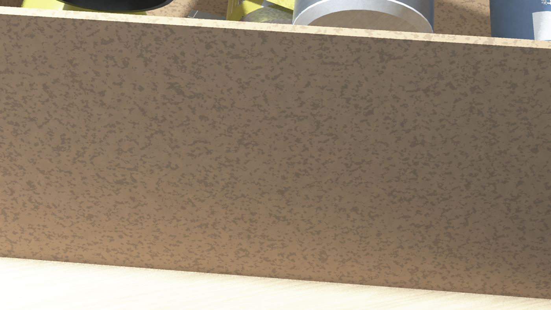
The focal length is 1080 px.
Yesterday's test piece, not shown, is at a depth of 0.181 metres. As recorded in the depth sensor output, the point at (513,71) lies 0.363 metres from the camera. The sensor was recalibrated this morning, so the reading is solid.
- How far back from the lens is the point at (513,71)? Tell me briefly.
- The point at (513,71) sits 0.363 metres from the camera.
